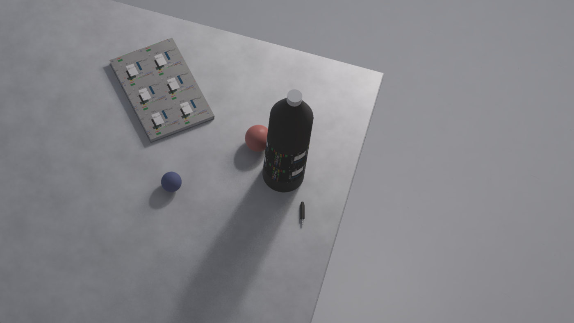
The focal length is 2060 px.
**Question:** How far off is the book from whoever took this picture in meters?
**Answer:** 4.38

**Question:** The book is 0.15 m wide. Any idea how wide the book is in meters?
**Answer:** 0.15

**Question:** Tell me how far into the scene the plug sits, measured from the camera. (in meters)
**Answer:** 4.25

